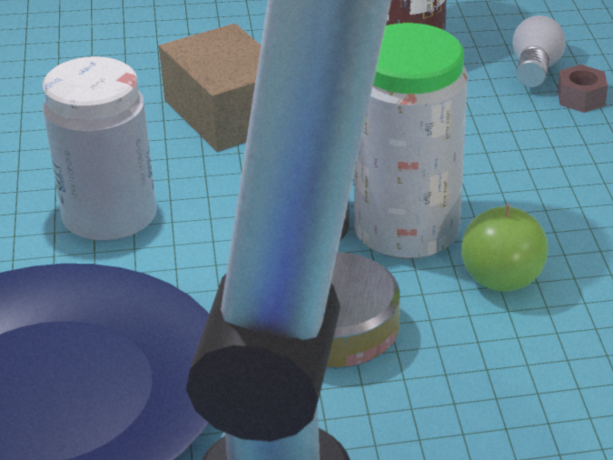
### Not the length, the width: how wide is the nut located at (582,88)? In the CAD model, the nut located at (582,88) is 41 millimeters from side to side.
41 millimeters.

